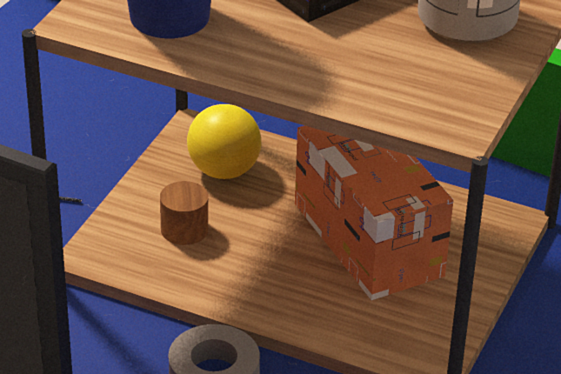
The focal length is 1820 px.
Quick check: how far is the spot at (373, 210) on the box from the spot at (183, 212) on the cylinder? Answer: 15 cm
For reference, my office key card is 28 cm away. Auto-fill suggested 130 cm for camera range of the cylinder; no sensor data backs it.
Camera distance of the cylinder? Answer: 132 cm
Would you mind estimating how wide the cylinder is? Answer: 3 cm
